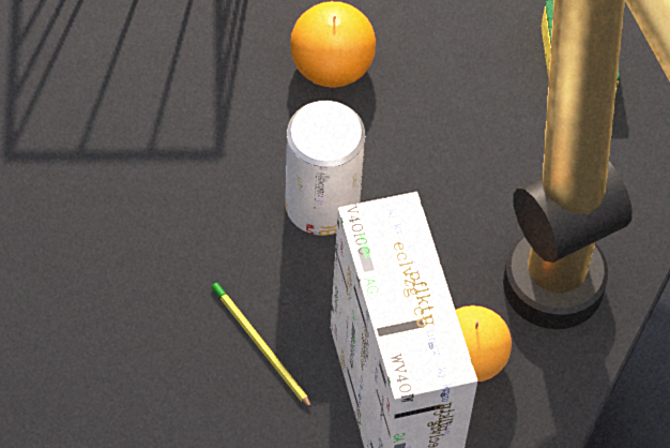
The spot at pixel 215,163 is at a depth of 1.94 m.
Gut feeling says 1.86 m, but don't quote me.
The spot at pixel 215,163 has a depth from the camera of 1.94 m.
